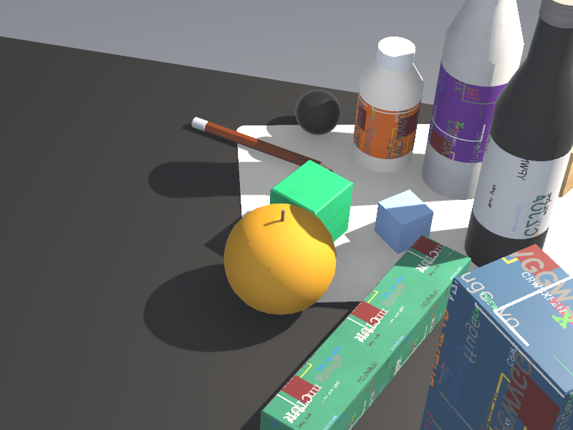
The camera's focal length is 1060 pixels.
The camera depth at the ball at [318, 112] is 91.6 cm.
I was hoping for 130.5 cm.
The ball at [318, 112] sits 91.6 cm from the camera.
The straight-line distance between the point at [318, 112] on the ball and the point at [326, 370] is 28.9 cm.
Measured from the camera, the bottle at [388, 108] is 86.5 cm away.
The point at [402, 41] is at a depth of 86.2 cm.
